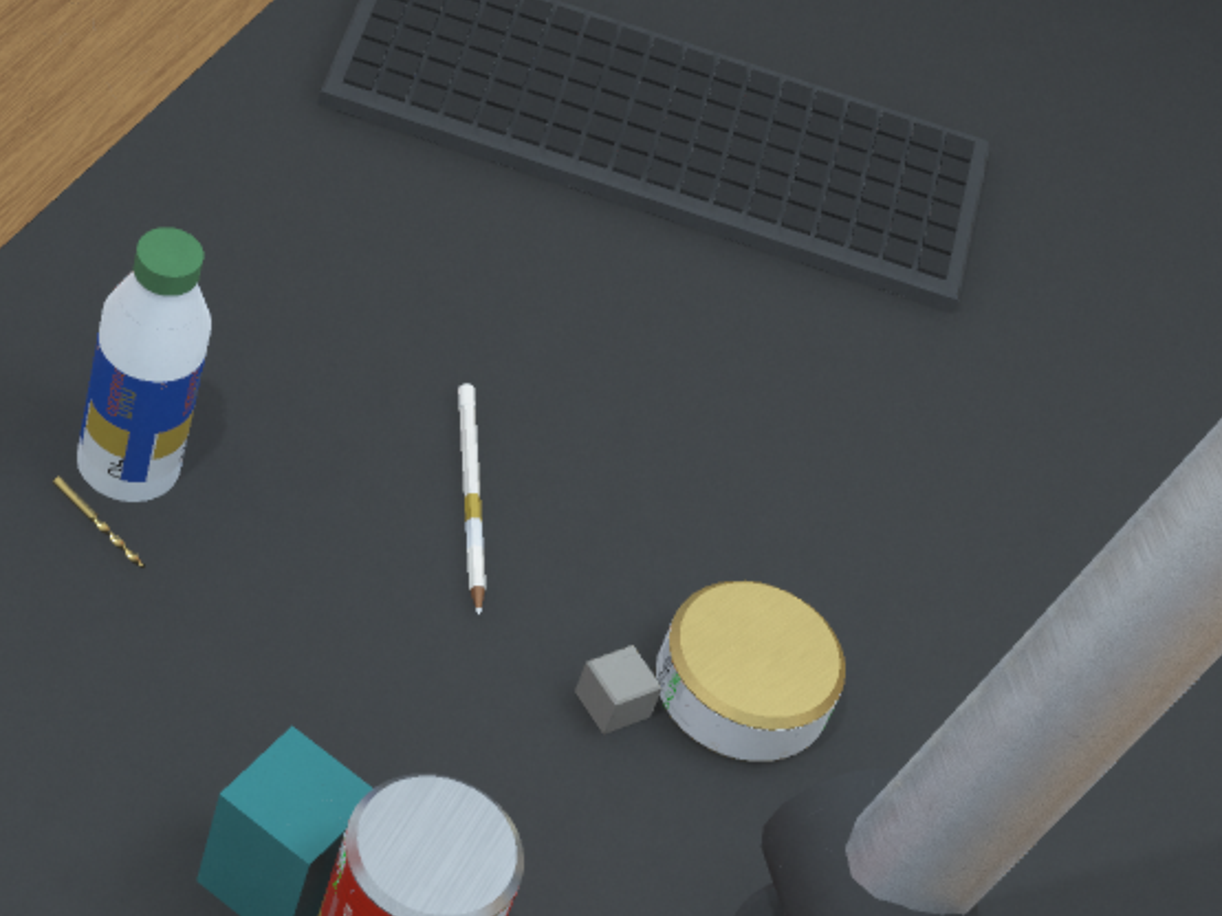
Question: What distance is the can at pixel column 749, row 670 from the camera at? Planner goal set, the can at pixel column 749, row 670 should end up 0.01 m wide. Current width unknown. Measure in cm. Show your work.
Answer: Physical size: about 8.4 cm
Opposite edges: (667, 630), (830, 712)
Apparent size = sqrt((830 - 667)^2 + (712 - 630)^2) = 182 px
Focal length: about 3210 px
Distance = focal length * physical size / apparent size = 3210 * 8.4 / 182 = 148.2 cm
